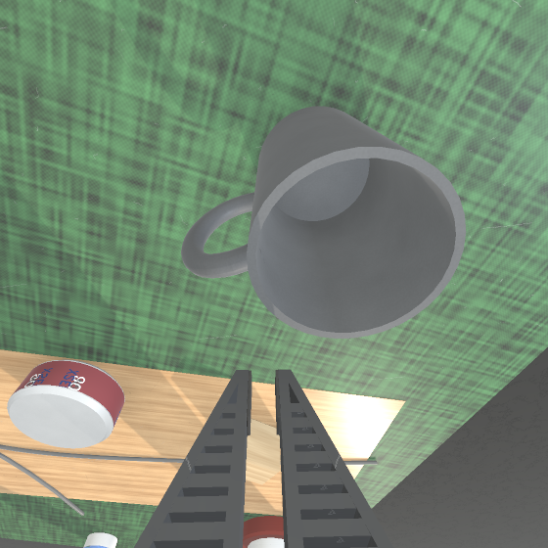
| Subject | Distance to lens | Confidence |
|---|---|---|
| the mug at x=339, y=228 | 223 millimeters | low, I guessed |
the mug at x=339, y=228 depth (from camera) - 195 millimeters
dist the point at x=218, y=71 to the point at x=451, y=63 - 122 millimeters
